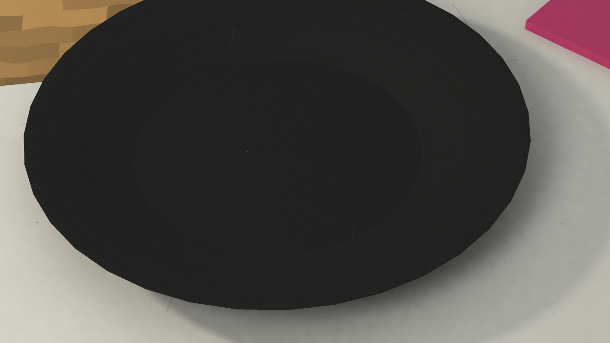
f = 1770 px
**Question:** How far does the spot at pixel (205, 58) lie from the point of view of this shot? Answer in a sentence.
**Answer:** It's about 1013 millimeters away.

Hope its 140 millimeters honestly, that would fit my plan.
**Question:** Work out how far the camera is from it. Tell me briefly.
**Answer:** Maybe 1013 millimeters.

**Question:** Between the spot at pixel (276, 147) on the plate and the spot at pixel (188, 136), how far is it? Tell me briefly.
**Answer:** Somewhere around 50 millimeters.

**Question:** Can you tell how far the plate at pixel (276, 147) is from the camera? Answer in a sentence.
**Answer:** The depth is 961 millimeters.

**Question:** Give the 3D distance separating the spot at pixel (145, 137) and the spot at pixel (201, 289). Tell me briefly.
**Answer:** Approximately 136 millimeters.

